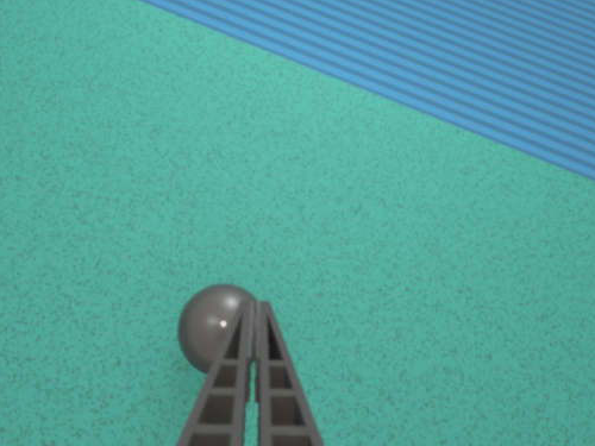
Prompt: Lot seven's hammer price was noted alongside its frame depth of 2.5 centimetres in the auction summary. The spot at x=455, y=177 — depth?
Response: I'd say 29.2 centimetres.

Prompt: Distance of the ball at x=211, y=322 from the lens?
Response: Estimated at 18 centimetres.

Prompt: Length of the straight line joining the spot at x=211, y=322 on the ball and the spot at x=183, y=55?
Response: Around 21.1 centimetres.

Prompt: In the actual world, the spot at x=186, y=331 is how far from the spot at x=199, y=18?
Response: My estimate is 128.6 centimetres.

